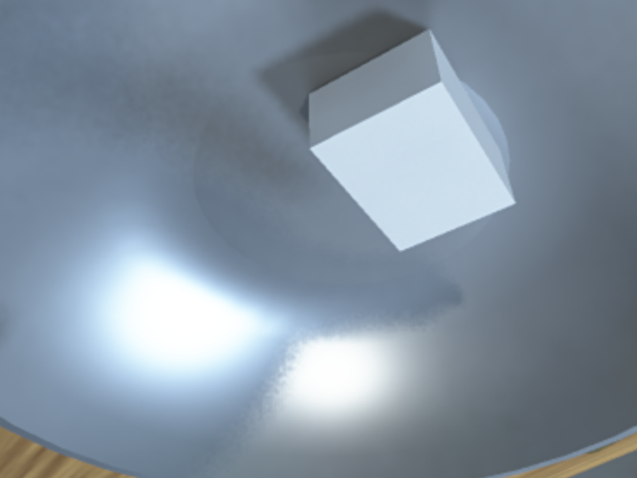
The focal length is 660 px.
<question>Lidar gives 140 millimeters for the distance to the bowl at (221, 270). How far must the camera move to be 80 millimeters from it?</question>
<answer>60 millimeters</answer>
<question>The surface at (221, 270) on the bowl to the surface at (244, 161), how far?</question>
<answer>31 millimeters</answer>
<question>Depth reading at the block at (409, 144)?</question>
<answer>97 millimeters</answer>
